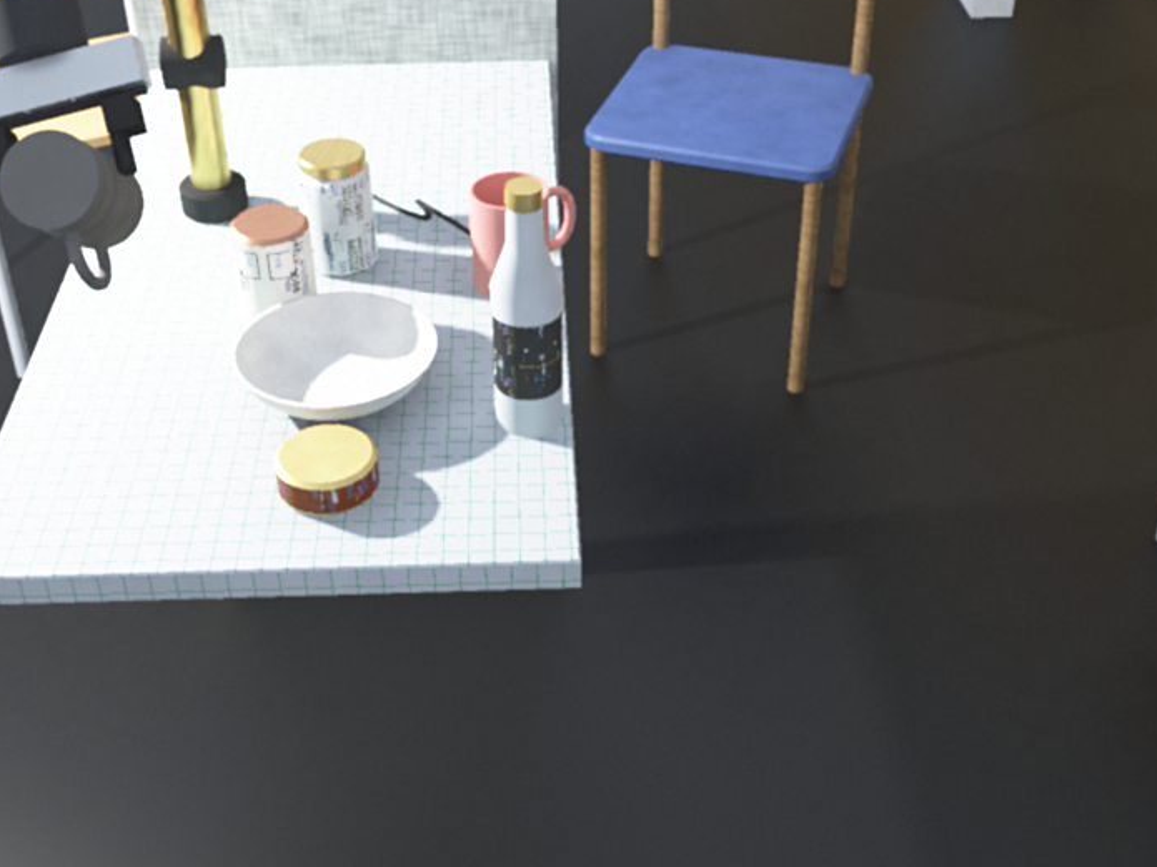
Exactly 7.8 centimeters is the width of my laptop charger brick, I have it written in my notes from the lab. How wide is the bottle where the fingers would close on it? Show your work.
Distance from the camera ~ 133.2 cm
Endpoints: (491, 307), (561, 306)
Size in the image = sqrt((561 - 491)**2 + (307 - 306)**2) = 70 px
Focal length ~ 1610 px
Physical size = distance from the camera * size in the image / focal length = 133.2 * 70 / 1610 = 5.8 cm
